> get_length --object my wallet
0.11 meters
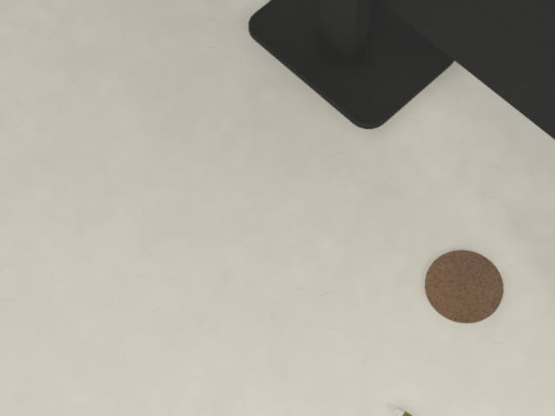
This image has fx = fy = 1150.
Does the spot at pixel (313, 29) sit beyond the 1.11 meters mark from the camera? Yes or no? yes
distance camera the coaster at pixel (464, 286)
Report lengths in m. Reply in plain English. The camera sees the coaster at pixel (464, 286) at a depth of 1.25 meters.
